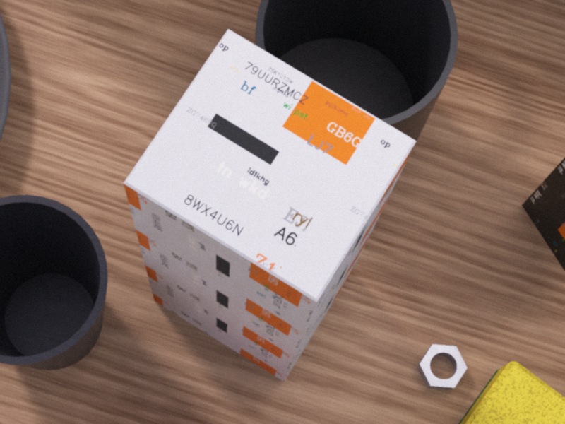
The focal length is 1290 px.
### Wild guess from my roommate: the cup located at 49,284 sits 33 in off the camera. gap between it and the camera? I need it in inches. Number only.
23.7

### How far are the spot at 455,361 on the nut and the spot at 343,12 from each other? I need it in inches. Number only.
6.8

